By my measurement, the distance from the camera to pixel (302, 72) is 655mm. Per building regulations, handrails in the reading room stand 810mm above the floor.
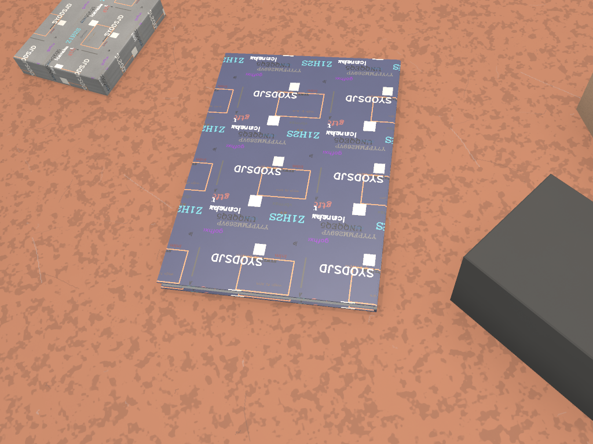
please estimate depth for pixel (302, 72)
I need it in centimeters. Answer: 65.5 cm
